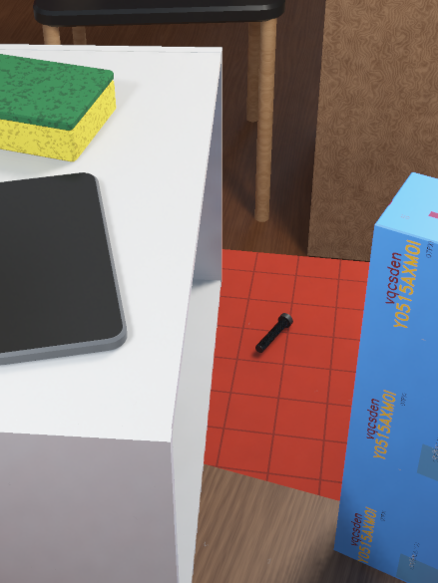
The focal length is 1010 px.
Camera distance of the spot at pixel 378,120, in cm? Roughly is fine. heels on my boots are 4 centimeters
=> The spot at pixel 378,120 sits about 172 centimeters away.
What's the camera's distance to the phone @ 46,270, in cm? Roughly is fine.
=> Roughly 55 centimeters.
